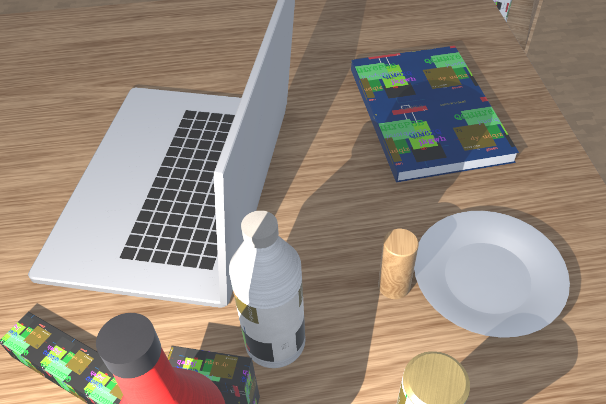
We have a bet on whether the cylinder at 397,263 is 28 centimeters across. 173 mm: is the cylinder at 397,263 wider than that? No
